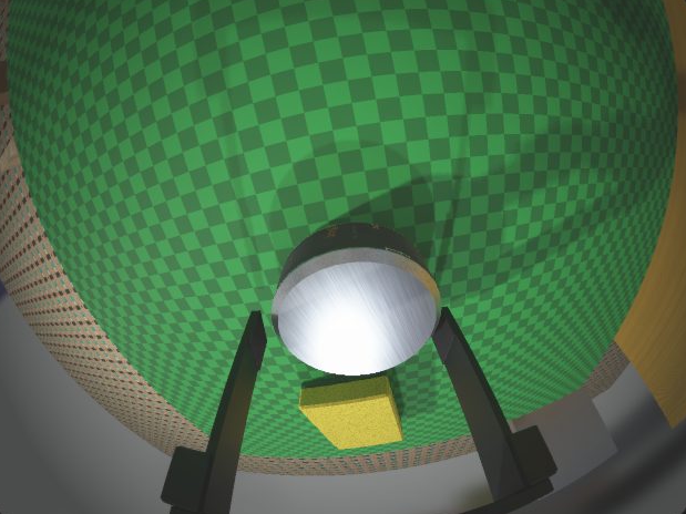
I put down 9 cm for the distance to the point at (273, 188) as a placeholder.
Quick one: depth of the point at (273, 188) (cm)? 12.4 centimetres
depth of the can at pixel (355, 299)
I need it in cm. 11.5 centimetres
